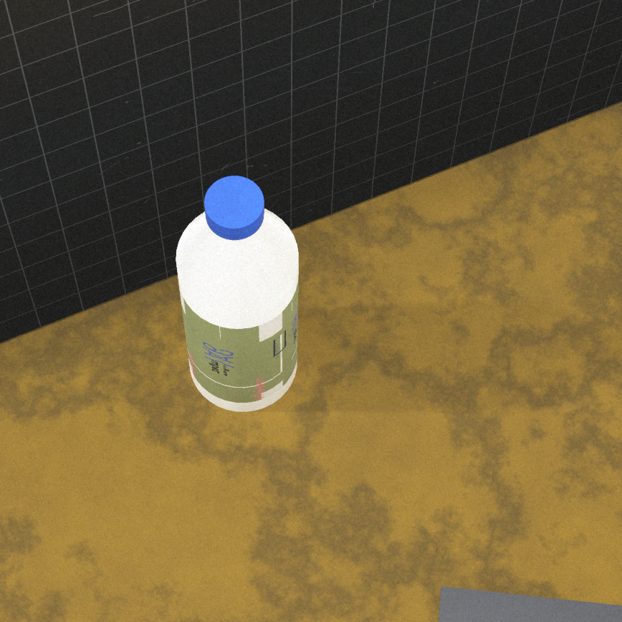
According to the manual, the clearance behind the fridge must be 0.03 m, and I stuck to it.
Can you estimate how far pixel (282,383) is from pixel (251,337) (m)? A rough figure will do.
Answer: 0.09 m.
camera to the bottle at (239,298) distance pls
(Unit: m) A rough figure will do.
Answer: 0.92 m.
